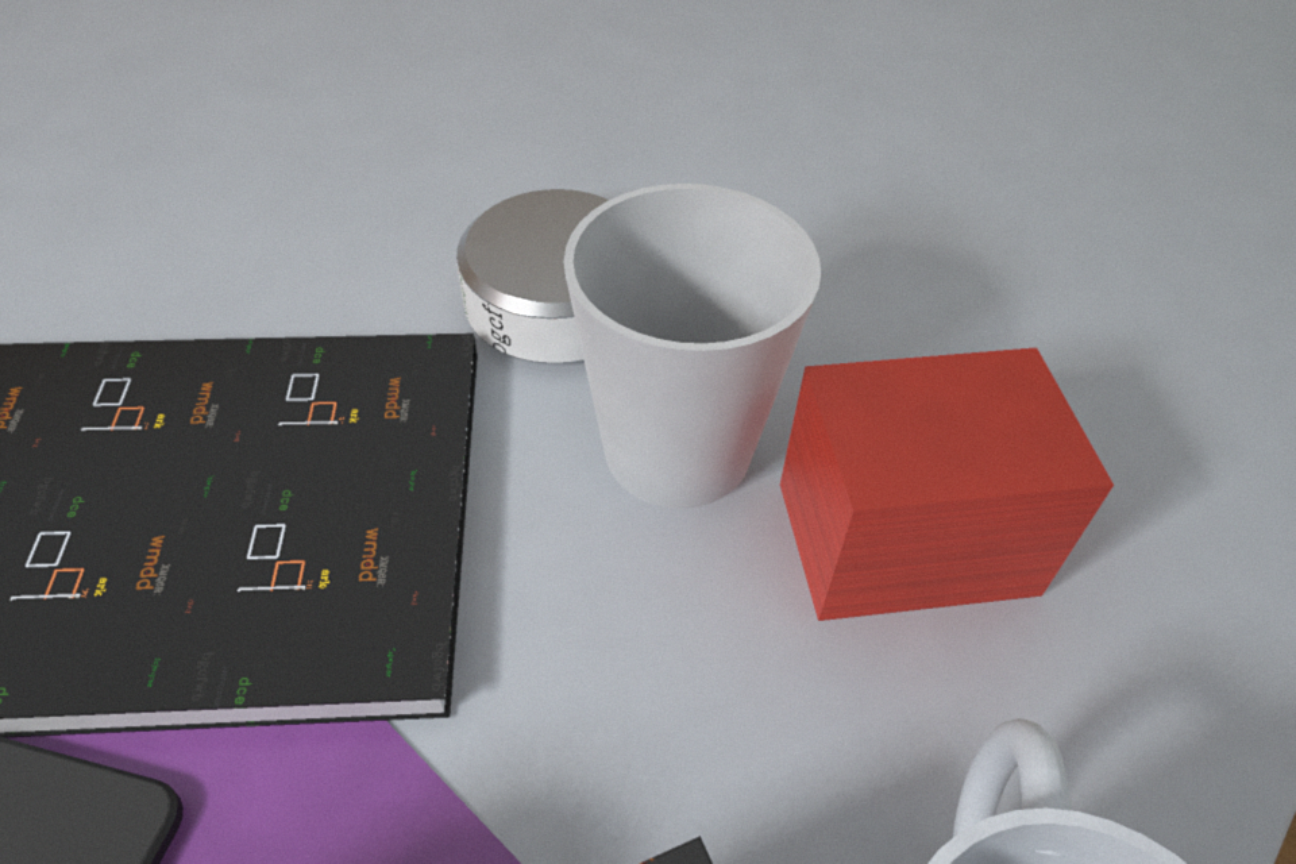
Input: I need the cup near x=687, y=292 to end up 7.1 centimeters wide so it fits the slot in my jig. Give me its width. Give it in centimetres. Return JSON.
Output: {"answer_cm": 7.4}
